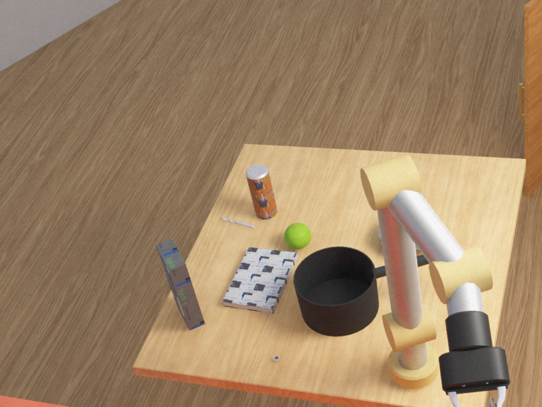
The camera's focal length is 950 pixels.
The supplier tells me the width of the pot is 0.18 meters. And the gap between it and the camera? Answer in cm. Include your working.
True size = 18.0 cm, as given
Endpoints: (293, 281), (378, 300)
Size in the image = √((378 − 293)² + (300 − 281)²) = 87 px
Depth = focal length × true size ÷ size in the image = 950 × 18.0 ÷ 87 = 196.6 cm
